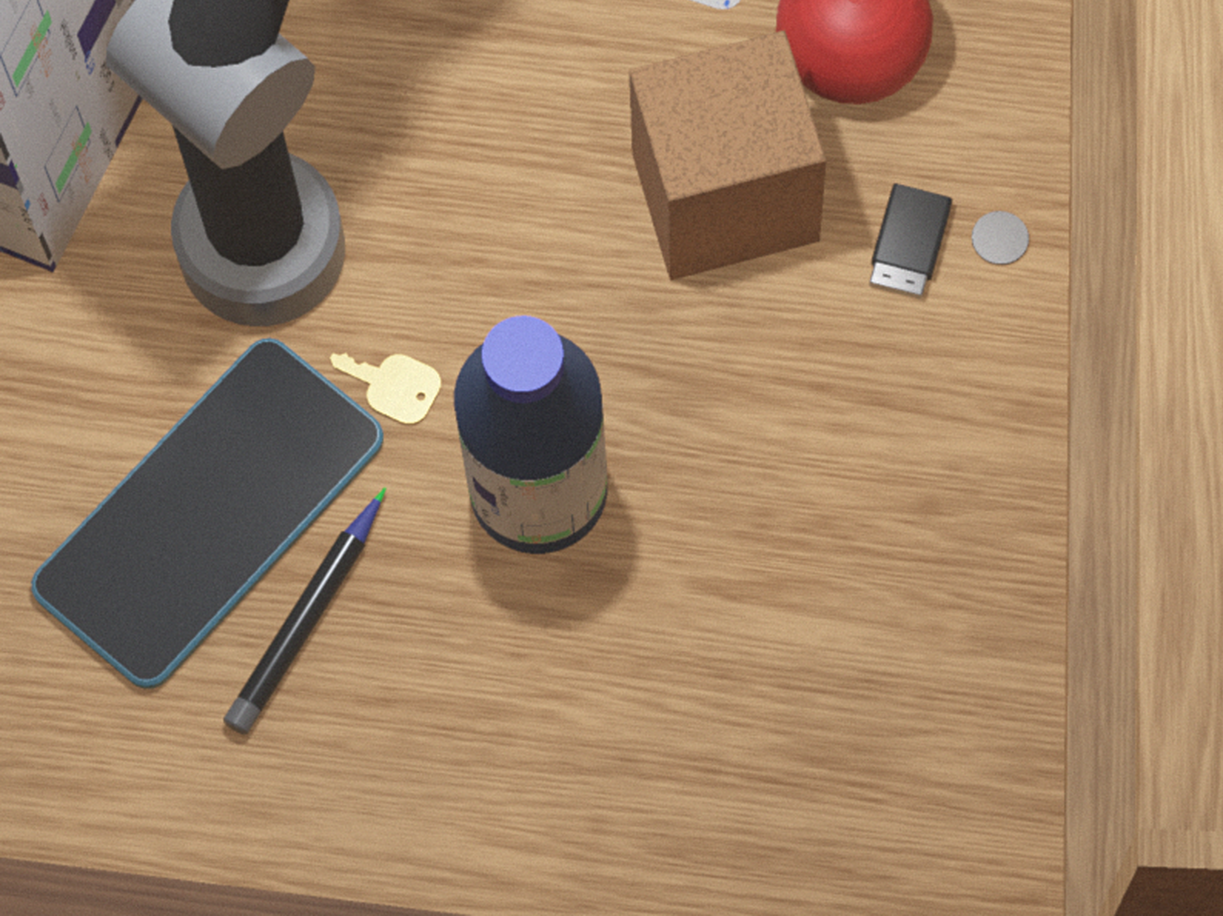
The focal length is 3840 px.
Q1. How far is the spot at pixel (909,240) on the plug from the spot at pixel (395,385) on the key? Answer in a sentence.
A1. I get 0.22 m.

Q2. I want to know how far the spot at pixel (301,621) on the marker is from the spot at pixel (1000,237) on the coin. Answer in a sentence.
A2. The distance is about 0.33 m.

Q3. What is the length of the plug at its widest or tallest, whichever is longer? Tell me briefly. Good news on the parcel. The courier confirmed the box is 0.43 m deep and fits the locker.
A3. around 0.05 m

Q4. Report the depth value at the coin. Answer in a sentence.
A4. The coin sits about 1.62 m away.

